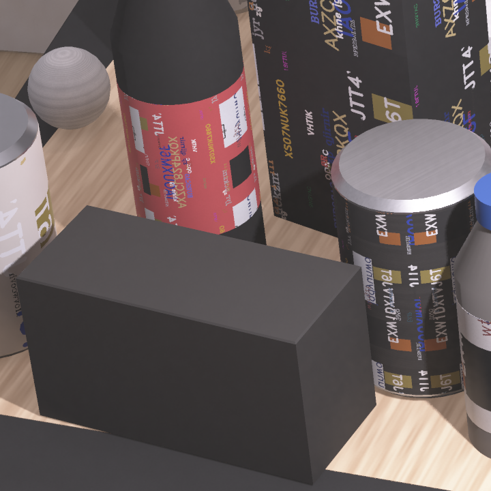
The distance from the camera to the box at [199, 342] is 1.54 m.
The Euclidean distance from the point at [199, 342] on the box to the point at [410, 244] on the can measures 0.1 m.
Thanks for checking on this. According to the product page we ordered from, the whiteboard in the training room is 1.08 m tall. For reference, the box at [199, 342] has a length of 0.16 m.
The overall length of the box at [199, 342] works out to 0.16 m.
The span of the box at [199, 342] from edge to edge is 0.1 m.
